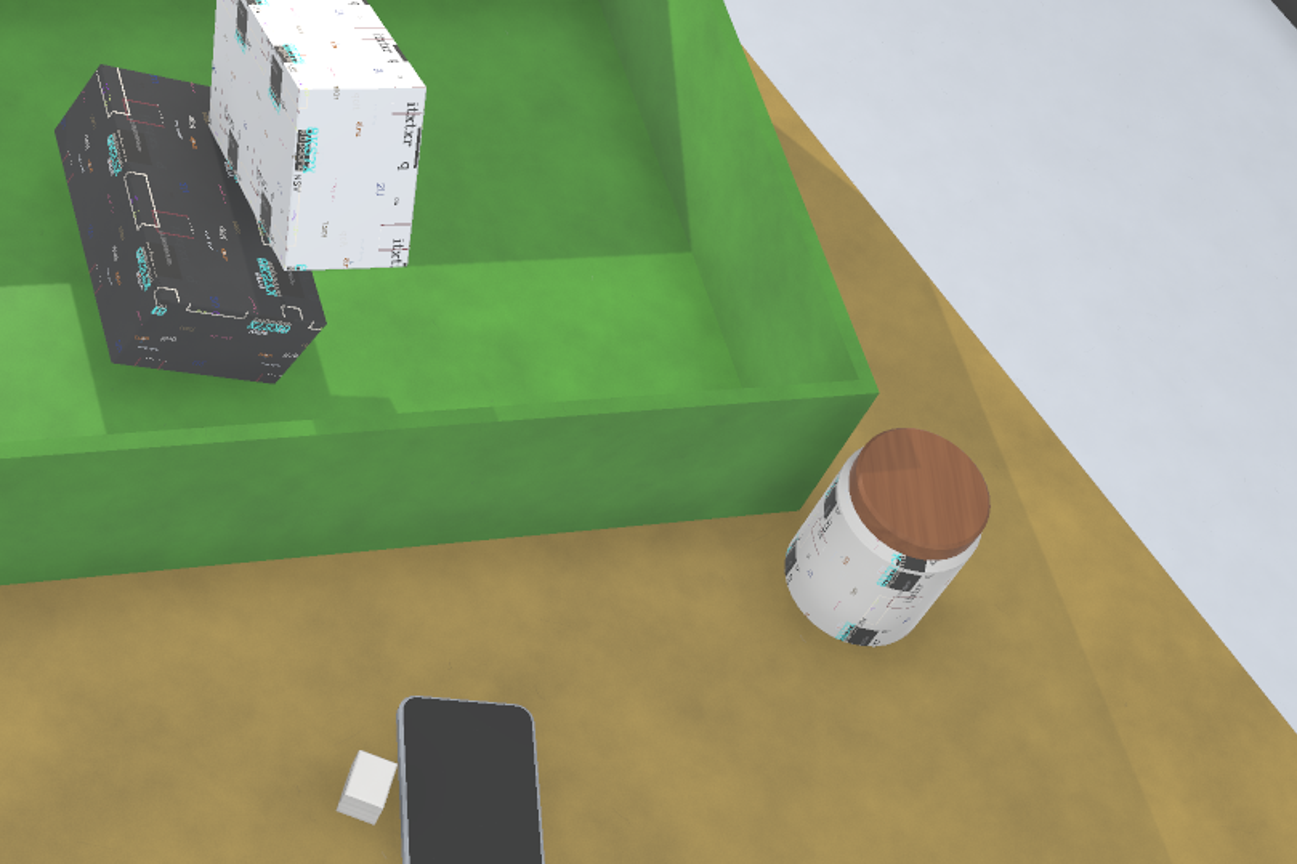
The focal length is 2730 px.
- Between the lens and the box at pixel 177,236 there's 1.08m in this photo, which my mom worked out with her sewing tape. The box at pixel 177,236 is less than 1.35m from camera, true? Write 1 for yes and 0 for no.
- 1
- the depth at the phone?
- ~1.04m
